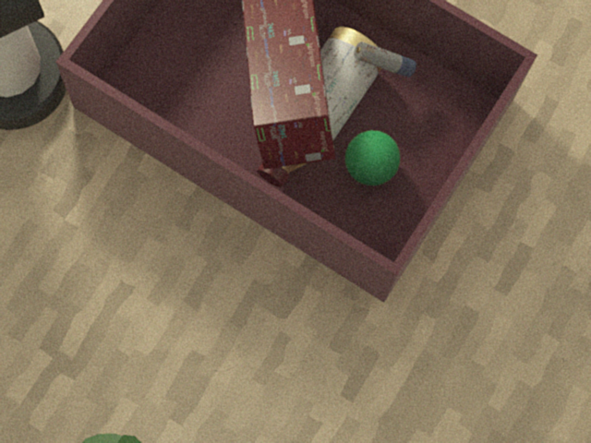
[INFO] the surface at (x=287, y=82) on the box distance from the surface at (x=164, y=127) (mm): 122
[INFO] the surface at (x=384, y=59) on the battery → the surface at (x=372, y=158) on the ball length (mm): 101
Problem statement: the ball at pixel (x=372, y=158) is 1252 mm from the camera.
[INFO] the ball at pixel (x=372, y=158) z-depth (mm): 1252
